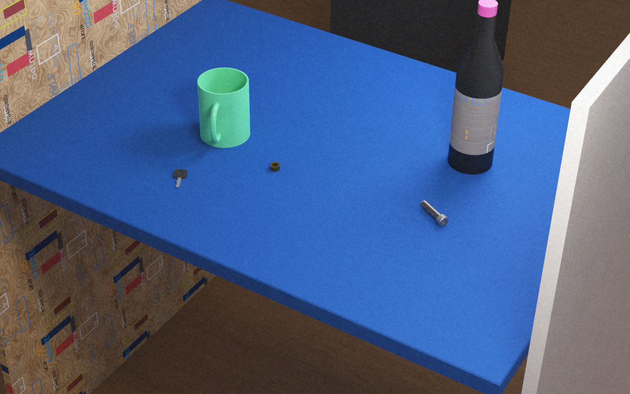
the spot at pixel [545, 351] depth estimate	1.47 meters.
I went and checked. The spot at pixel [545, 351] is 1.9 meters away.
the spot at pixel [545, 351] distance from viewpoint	1.9 meters.
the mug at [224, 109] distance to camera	2.52 meters.
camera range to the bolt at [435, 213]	2.37 meters.
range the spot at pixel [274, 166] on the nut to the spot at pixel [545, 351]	0.83 meters.
